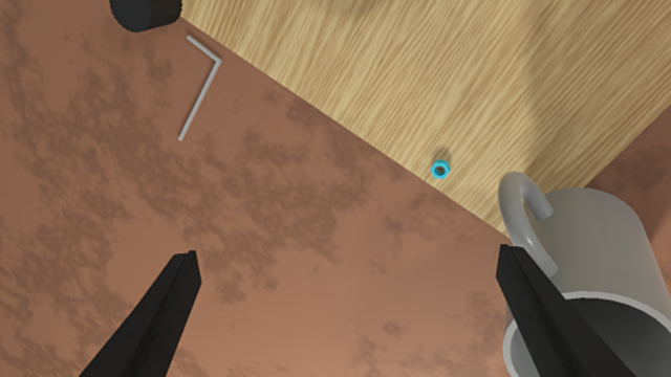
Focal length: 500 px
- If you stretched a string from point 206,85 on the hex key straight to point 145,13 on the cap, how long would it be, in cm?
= 5.6
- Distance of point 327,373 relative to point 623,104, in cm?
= 28.5
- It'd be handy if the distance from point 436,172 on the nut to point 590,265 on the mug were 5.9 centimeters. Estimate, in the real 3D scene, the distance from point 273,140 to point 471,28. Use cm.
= 13.7
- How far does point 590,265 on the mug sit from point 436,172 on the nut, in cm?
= 10.4
